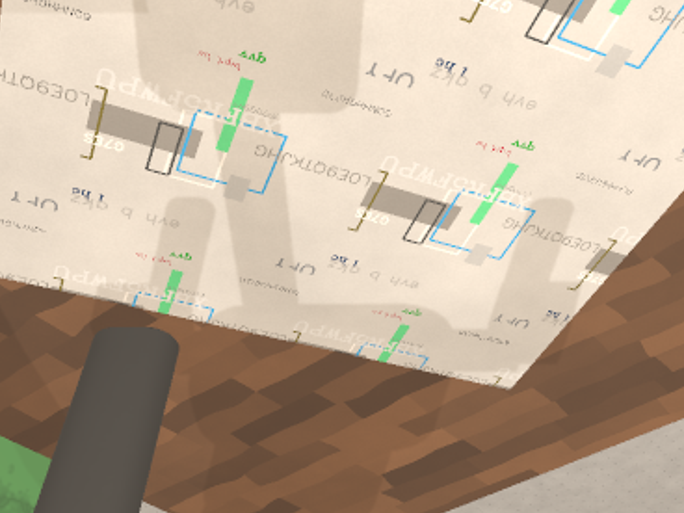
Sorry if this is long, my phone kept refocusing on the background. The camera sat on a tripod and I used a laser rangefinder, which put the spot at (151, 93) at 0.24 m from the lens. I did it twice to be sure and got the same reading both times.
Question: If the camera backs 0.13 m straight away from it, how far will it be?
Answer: 0.37 m

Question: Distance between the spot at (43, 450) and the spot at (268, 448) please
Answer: 0.096 m

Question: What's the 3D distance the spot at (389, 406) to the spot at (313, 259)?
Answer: 0.095 m

